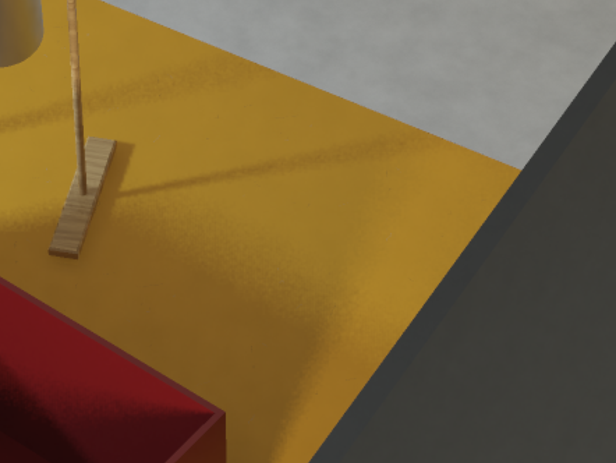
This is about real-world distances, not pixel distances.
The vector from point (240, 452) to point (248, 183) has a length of 0.3 m.
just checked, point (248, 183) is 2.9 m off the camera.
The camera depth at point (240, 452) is 2.7 m.
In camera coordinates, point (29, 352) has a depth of 2.6 m.
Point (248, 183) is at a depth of 2.9 m.
